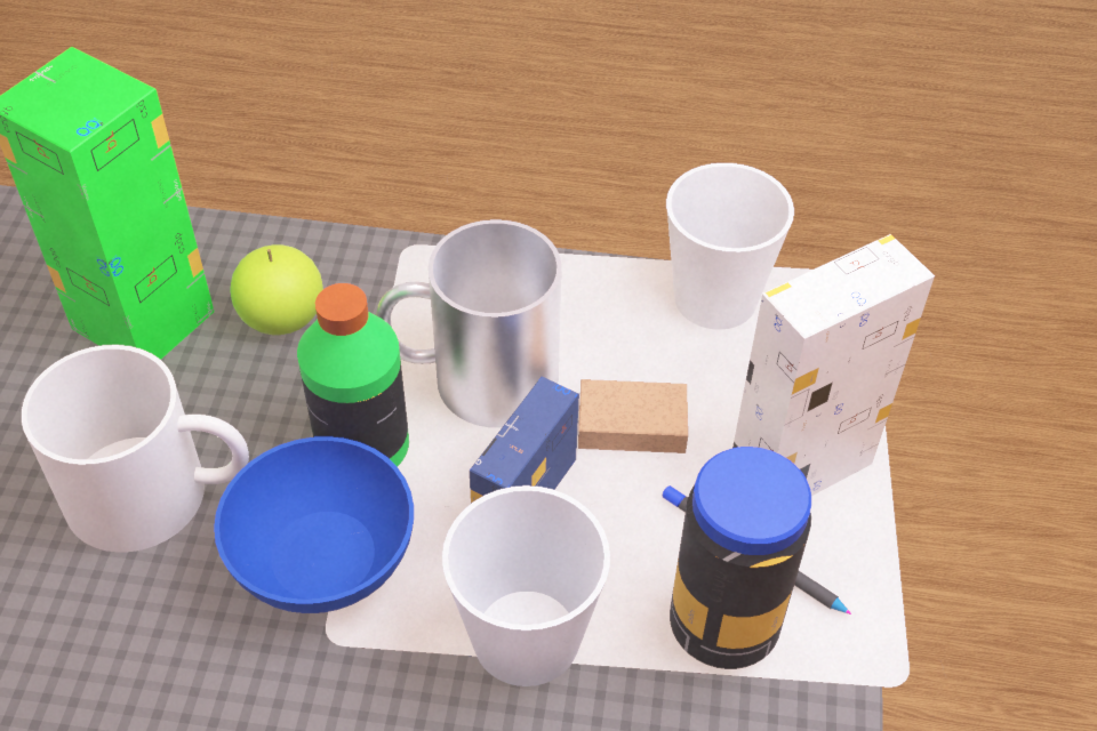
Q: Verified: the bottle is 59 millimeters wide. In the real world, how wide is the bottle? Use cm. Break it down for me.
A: Actual size ≈ 5.9 cm, as given
Answer: 5.9 cm
